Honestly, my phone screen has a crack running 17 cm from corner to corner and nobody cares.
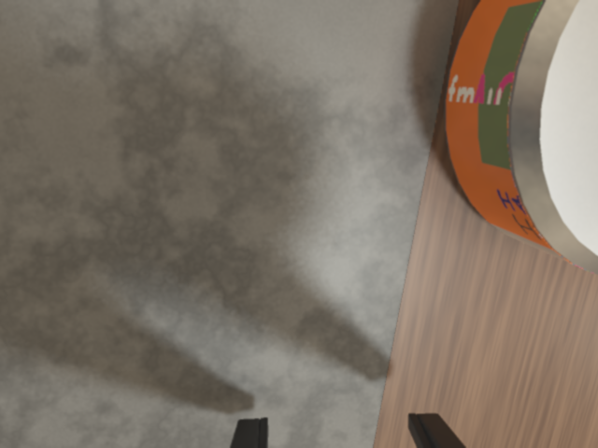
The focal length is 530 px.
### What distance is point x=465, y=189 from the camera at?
14 cm

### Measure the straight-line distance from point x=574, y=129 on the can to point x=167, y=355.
11 cm

